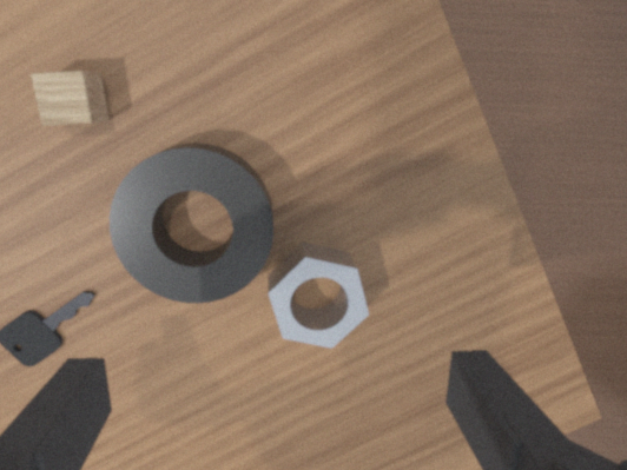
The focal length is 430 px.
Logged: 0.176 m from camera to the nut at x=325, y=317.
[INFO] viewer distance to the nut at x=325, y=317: 0.176 m.
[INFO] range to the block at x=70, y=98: 0.135 m.
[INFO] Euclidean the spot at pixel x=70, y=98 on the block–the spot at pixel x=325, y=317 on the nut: 0.121 m.
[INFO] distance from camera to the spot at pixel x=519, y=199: 0.18 m.
